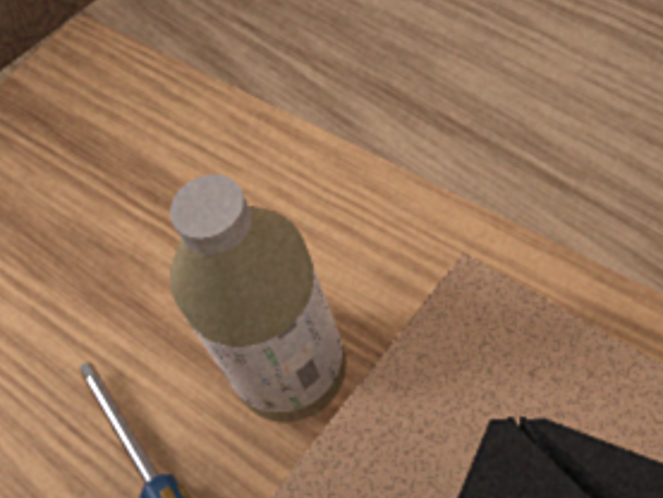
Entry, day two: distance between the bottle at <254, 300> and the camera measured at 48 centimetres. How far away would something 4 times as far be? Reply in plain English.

It works out to 192 centimetres.

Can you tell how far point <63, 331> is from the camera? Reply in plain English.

Depth: 68.7 centimetres.

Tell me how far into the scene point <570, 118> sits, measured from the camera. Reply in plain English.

That's 71.5 centimetres.

